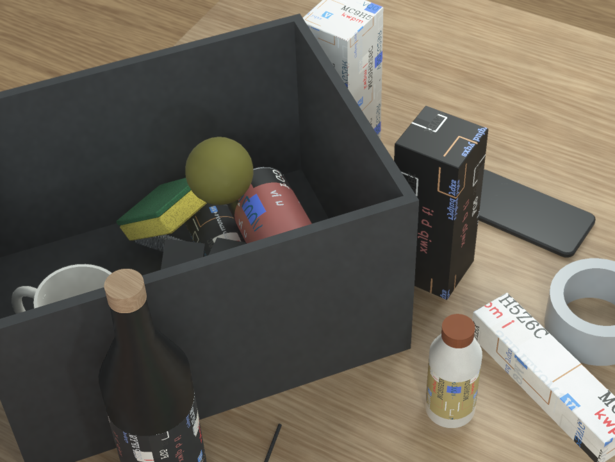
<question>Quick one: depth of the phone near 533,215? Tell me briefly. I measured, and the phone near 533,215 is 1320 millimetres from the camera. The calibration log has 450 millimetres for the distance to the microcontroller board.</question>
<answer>That's 1320 millimetres.</answer>
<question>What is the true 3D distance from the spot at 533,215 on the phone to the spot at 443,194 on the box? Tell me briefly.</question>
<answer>216 millimetres</answer>
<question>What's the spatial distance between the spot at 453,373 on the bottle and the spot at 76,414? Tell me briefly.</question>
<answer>351 millimetres</answer>
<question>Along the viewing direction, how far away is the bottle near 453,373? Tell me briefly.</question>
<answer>1077 millimetres.</answer>
